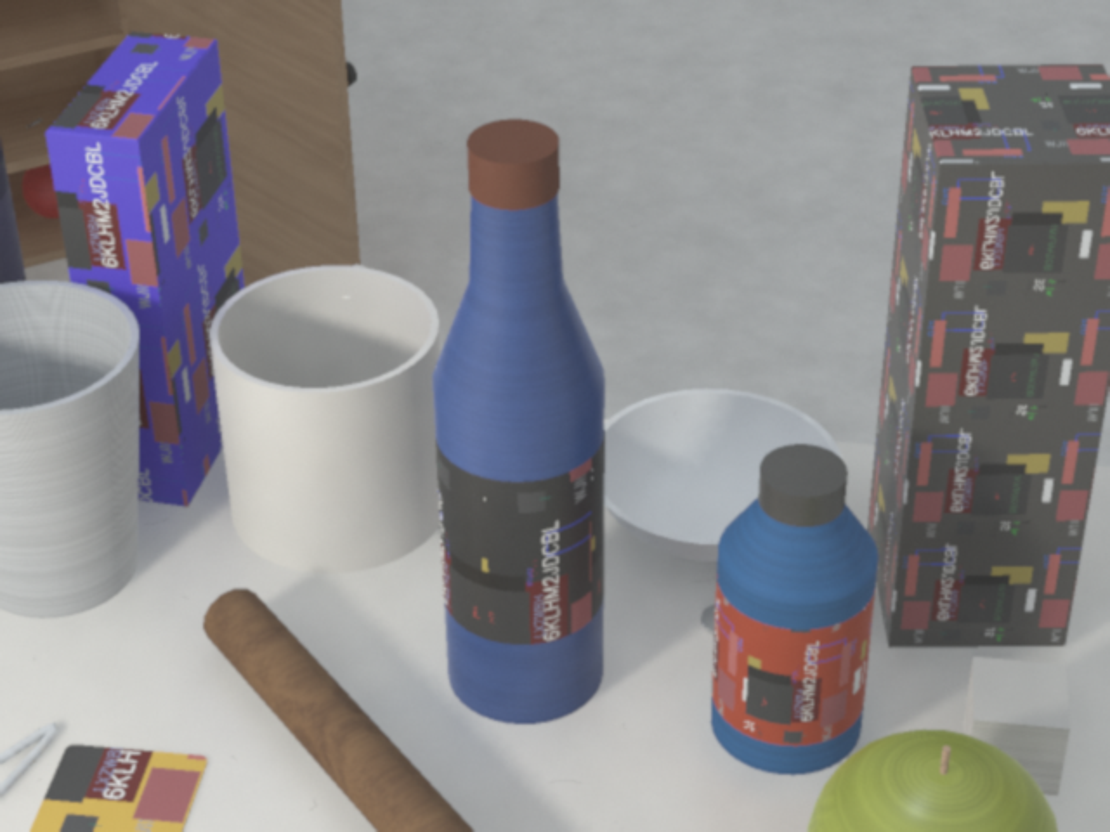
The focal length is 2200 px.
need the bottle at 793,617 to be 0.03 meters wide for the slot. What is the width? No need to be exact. 0.06 meters.
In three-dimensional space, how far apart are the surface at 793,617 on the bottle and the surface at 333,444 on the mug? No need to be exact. 0.2 meters.
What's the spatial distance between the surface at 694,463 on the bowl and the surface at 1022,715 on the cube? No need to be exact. 0.21 meters.
